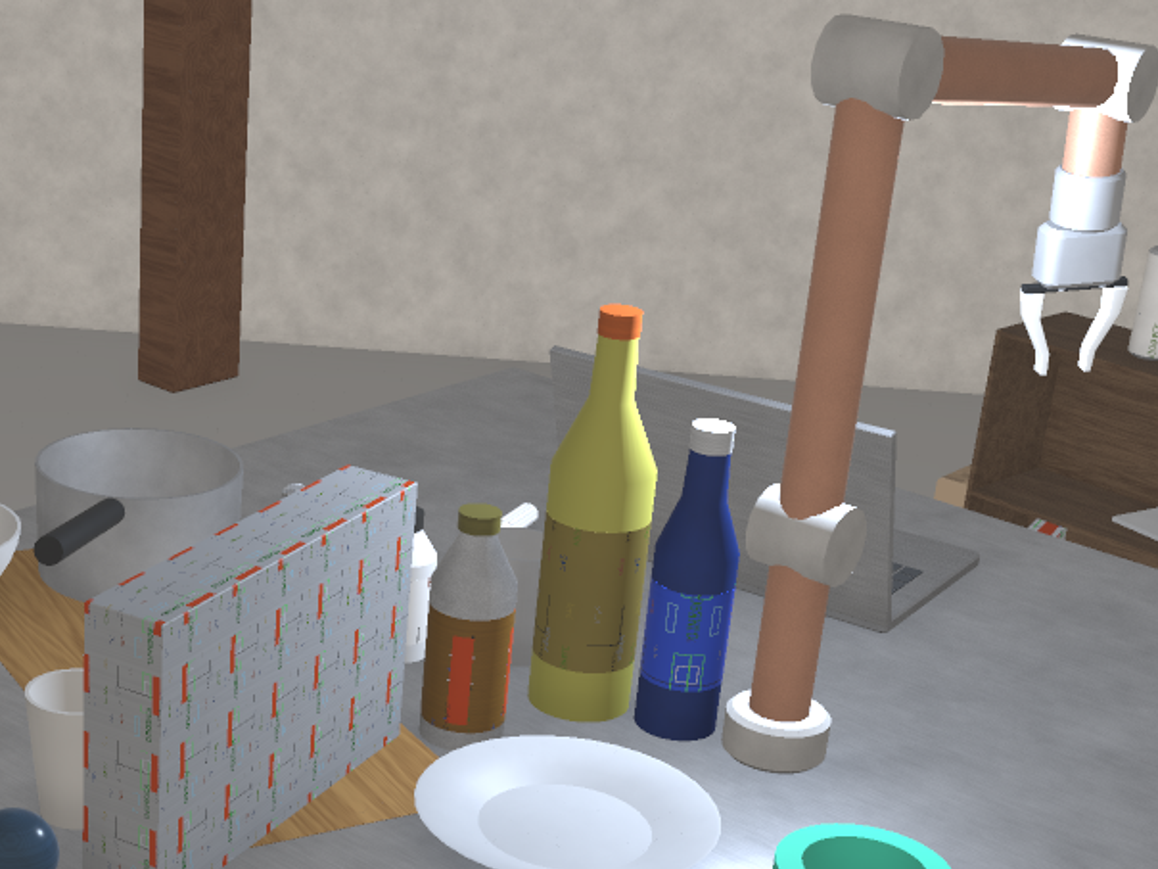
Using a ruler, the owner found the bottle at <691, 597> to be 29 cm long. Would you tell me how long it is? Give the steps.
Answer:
True size = 29.0 cm (given)
There's nothing to calculate: the length is 29.0 cm.
